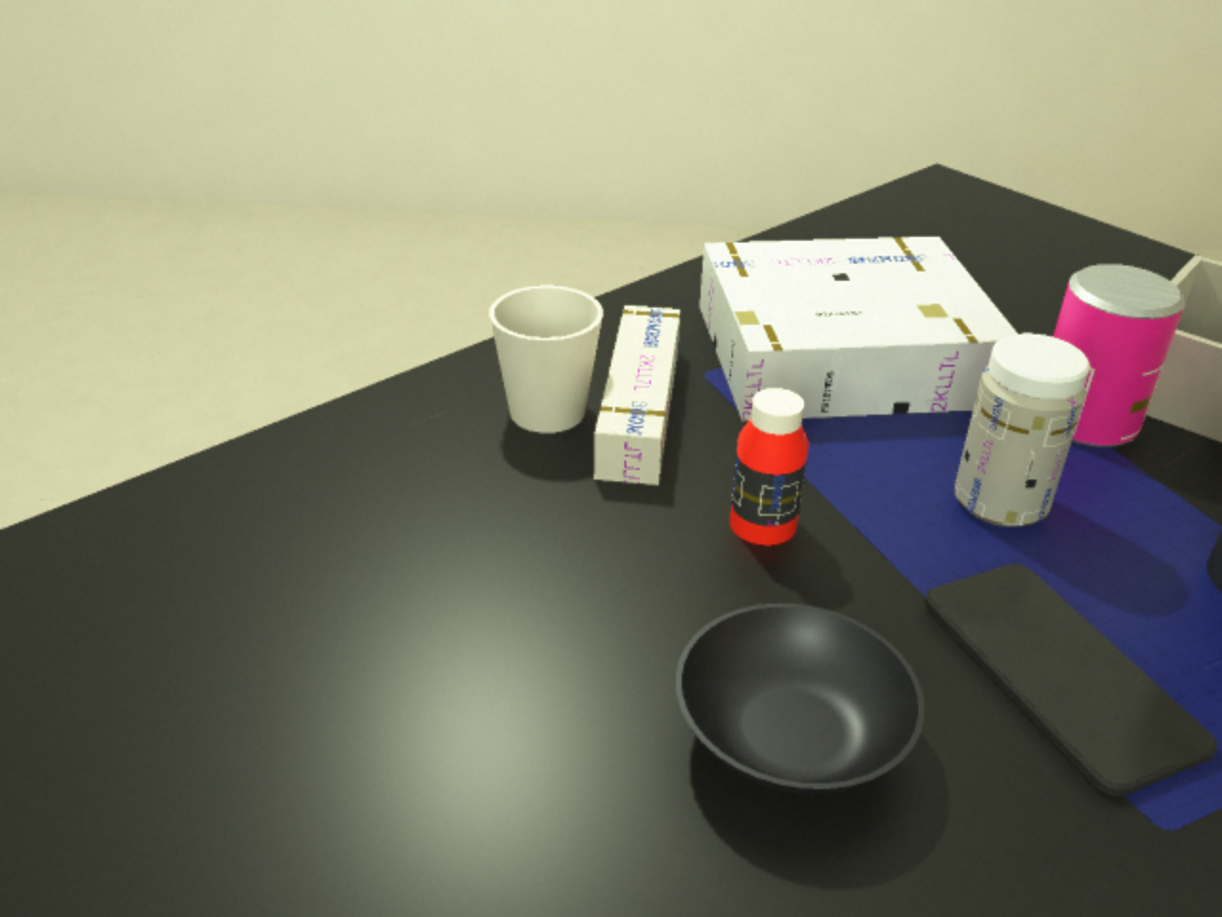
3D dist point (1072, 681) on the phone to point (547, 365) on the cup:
0.375 metres.
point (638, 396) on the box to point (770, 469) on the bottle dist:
0.133 metres.
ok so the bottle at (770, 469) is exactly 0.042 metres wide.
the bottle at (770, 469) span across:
0.042 metres.
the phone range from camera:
0.61 metres.
